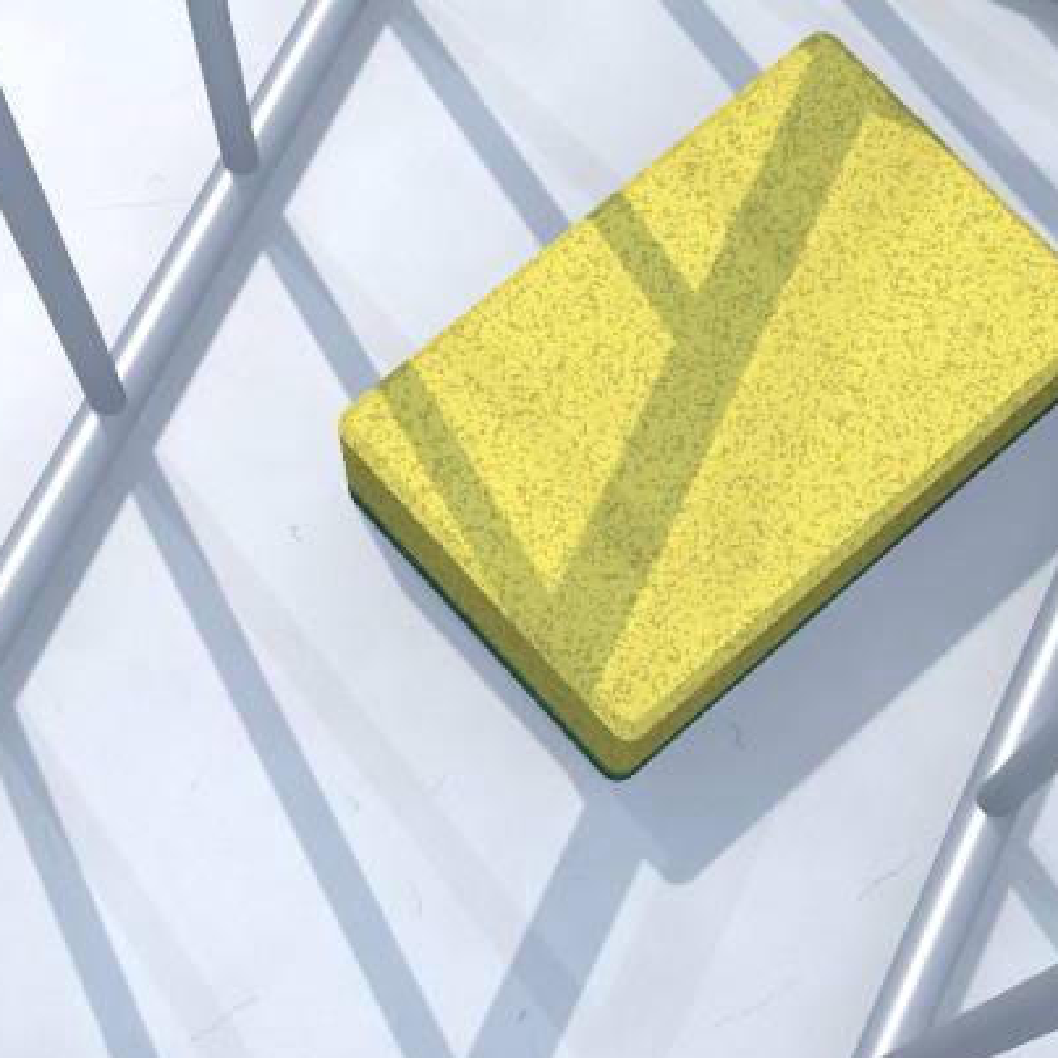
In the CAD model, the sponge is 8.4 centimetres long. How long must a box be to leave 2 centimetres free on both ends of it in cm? 12.4
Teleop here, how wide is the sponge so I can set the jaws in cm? 5.5
